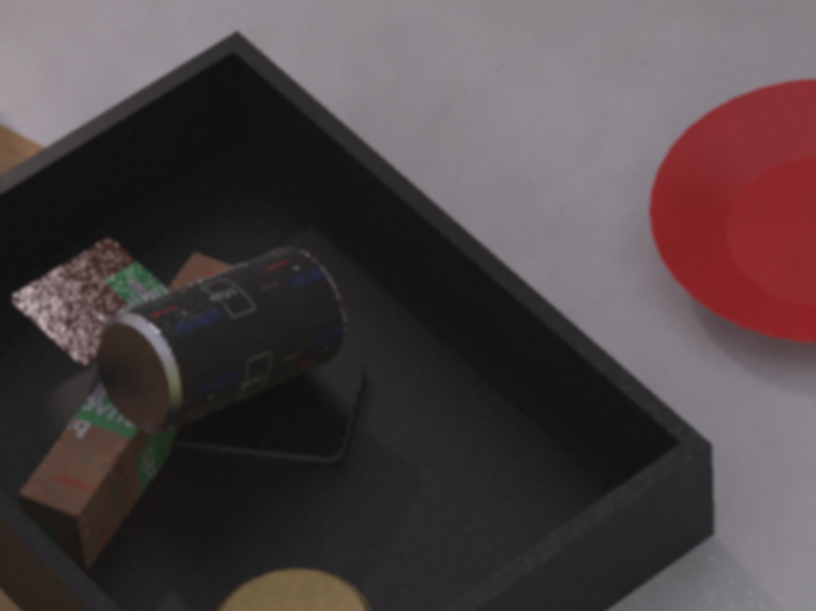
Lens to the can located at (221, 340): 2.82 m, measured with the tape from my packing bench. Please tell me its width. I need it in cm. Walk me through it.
Distance from the camera ≈ 282.0 cm, as given
Edges: (197, 281), (244, 397)
Span in the image = √((244 − 197)² + (397 − 281)²) = 125 px
Focal length ≈ 4630 px
Actual span = distance from the camera × span in the image ÷ focal length = 282.0 × 125 ÷ 4630 = 7.6 cm
